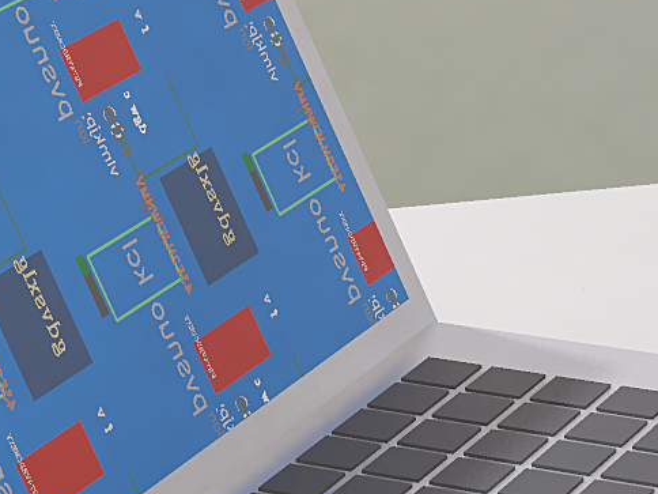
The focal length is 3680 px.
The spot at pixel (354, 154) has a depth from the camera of 1.01 m.
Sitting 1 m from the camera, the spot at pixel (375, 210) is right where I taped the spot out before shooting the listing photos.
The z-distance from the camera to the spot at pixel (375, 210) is 1 m.
